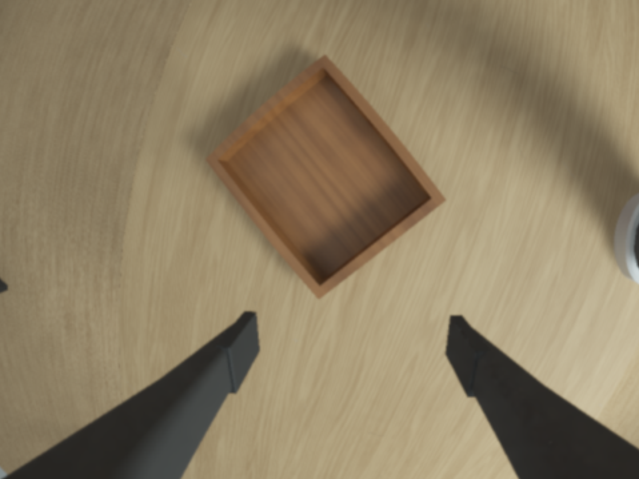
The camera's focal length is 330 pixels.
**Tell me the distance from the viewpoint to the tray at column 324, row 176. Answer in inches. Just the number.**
9.5

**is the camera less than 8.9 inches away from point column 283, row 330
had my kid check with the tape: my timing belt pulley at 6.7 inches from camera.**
no

